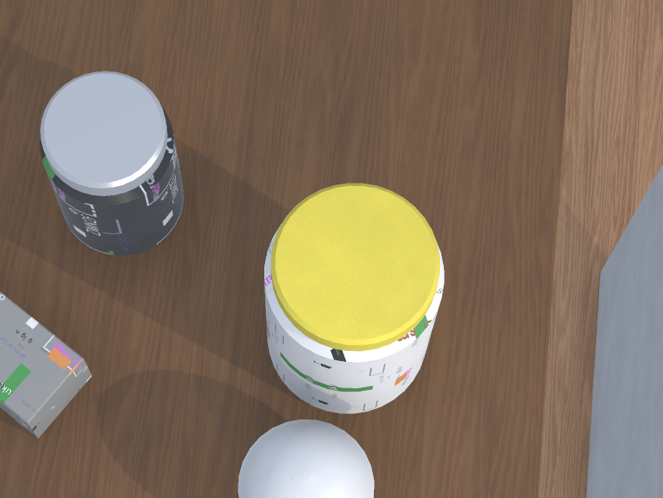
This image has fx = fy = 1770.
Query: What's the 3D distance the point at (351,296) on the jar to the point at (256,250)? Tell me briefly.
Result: I'd say 6.2 inches.
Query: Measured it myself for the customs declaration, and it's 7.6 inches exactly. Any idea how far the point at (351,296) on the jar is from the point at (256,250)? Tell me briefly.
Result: I'll go with the given 7.6 inches.
